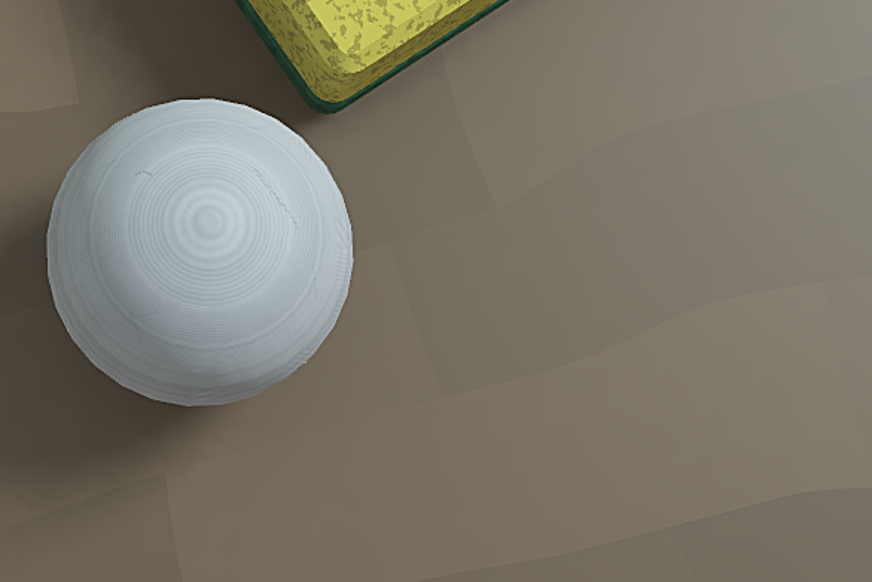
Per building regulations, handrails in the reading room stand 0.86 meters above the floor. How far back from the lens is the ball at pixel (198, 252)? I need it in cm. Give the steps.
Actual span ≈ 3.8 cm
Endpoints: (48, 253), (351, 253)
Span in pixels = 351 - 48 = 303 px
Focal length ≈ 2110 px
Distance from the camera = focal length × actual span / span in pixels = 2110 × 3.8 / 303 = 26.5 cm
